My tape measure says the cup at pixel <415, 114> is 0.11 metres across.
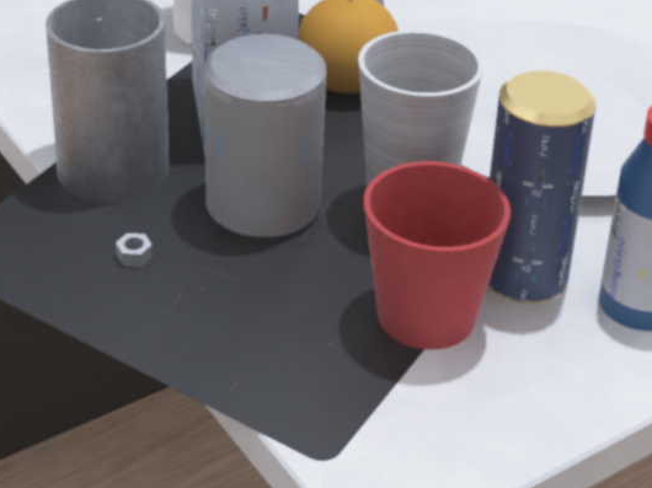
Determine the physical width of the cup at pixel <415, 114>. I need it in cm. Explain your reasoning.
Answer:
Actual size: about 11.0 cm (given)
No estimate is needed, so the answer is 11.0 cm.
